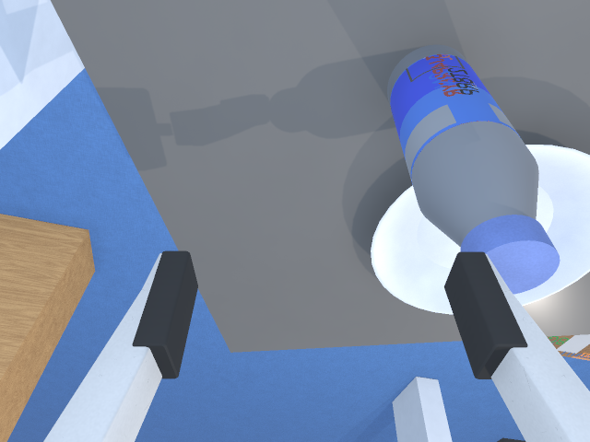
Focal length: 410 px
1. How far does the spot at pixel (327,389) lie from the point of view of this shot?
203.3 cm.
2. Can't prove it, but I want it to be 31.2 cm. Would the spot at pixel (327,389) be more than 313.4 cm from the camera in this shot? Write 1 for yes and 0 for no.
0
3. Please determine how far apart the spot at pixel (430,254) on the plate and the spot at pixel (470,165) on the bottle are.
20.8 cm.
